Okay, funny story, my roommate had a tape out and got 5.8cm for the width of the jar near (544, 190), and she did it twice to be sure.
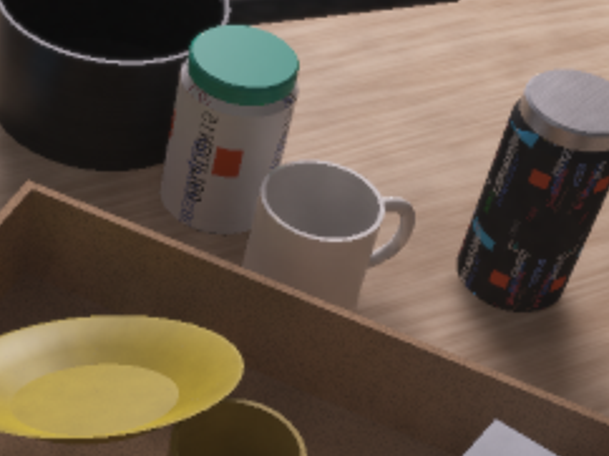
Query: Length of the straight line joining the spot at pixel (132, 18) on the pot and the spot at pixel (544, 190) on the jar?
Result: ~30.1cm
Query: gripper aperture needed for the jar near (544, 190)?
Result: 5.8cm
